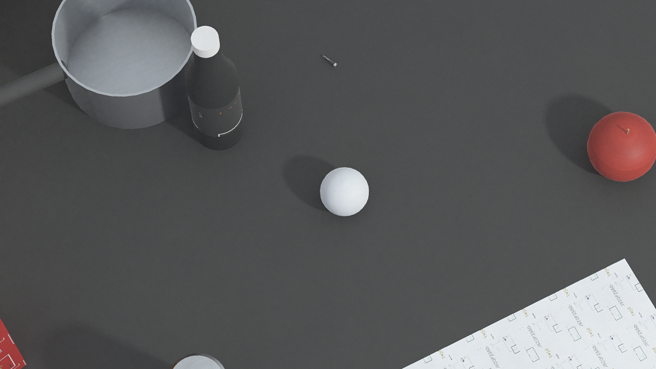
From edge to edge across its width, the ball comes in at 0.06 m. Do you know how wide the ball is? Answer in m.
From what you told me, 0.06 m.
